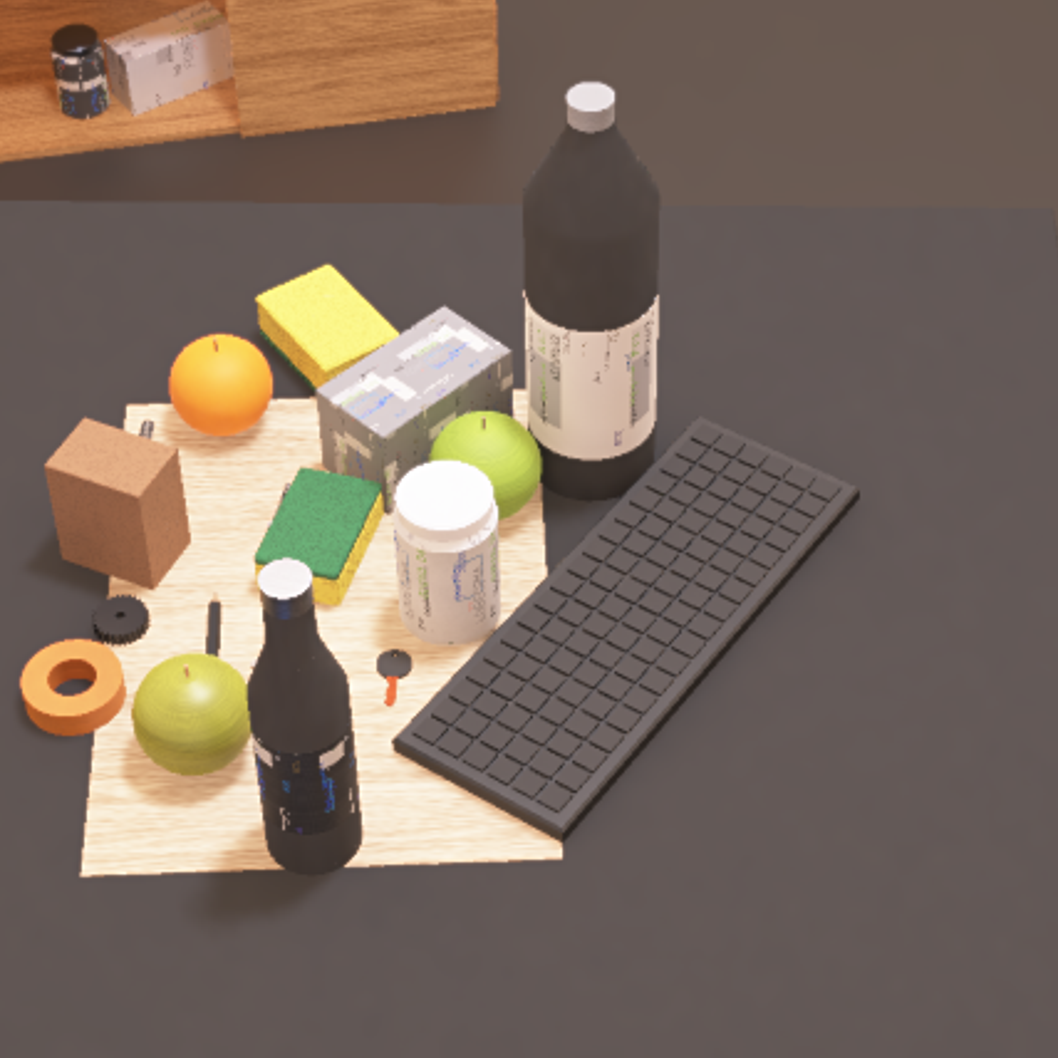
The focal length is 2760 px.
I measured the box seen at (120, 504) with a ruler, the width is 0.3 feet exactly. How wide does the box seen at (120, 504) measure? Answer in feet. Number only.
0.3
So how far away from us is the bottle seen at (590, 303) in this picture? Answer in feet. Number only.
5.4
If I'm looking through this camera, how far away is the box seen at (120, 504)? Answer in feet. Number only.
5.5
